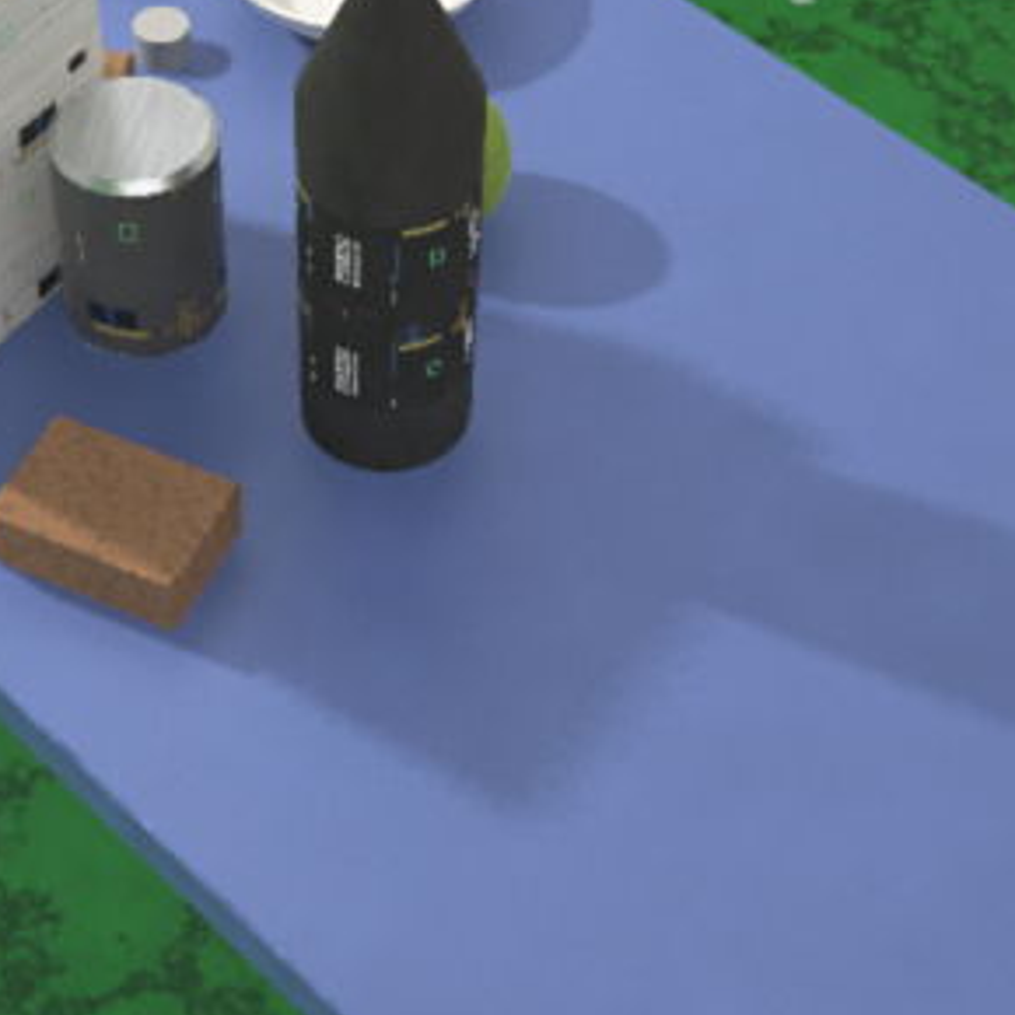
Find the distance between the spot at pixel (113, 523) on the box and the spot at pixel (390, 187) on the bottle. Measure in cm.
18.7 centimeters

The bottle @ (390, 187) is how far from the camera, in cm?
100.6 centimeters

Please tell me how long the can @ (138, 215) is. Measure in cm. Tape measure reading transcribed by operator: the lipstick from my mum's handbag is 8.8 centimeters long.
12.3 centimeters

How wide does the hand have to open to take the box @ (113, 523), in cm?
9.3 centimeters

